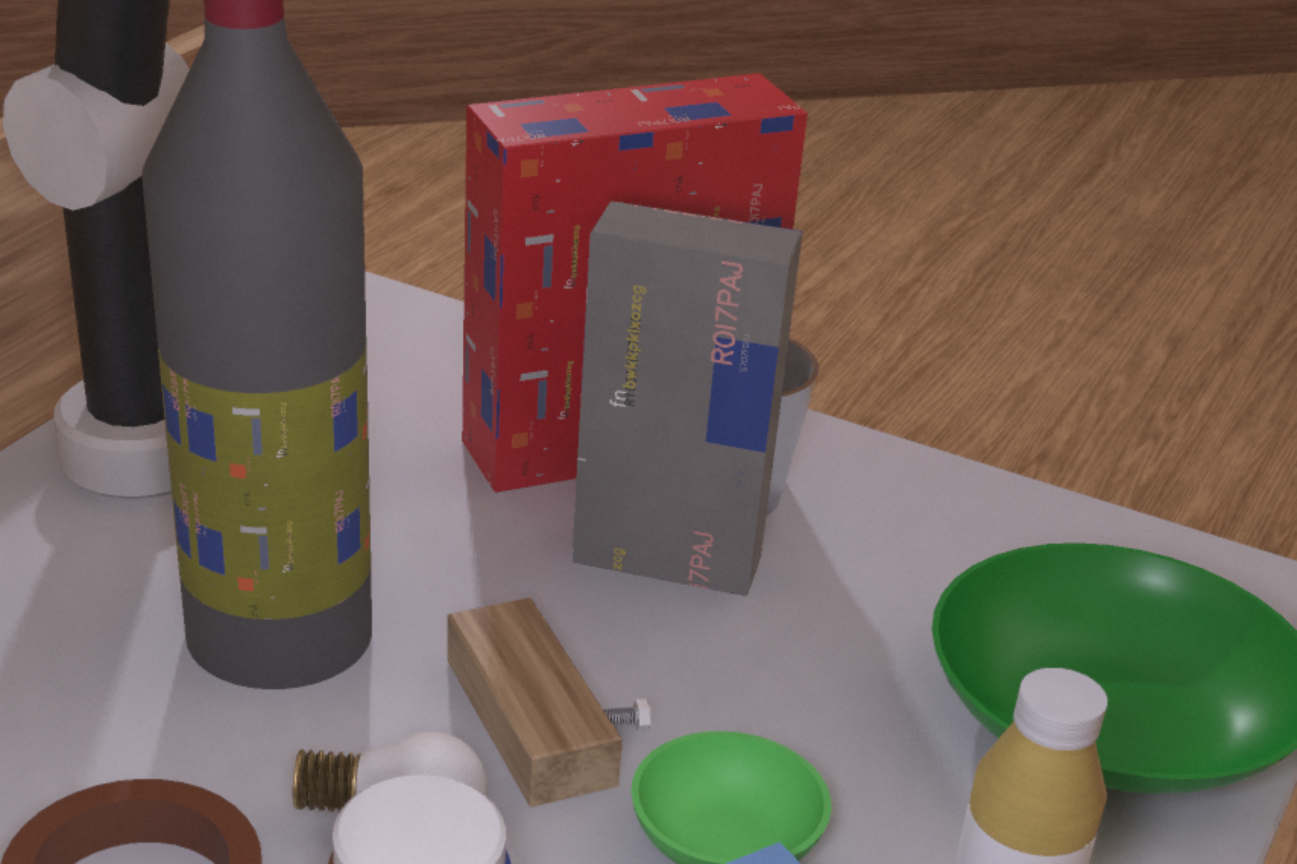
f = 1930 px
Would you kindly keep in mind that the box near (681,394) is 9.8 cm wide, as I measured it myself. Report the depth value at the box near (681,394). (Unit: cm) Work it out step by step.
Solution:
Real span ≈ 9.8 cm (as stated)
Endpoints: (581, 386), (777, 411)
Apparent span = √((777 - 581)² + (411 - 386)²) = 198 px
Depth = focal length × real span / apparent span = 1930 × 9.8 / 198 = 95.5 cm
